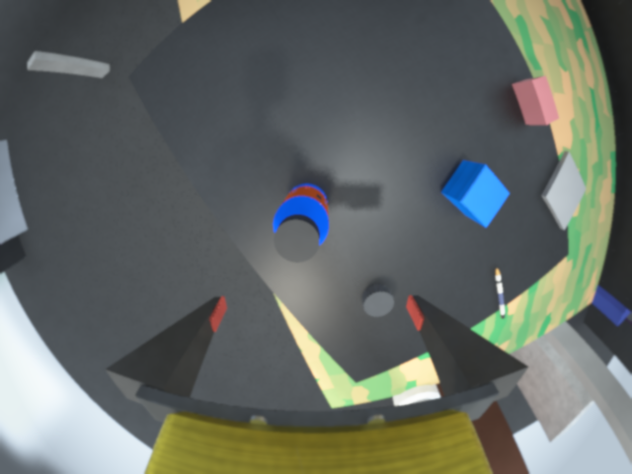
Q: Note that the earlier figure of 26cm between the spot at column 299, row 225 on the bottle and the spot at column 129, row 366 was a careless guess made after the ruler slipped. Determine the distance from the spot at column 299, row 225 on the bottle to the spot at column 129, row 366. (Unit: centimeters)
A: 12.2
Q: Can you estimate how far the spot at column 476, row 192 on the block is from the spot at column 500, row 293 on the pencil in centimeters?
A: 19.4
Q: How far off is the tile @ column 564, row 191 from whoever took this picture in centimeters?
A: 22.2
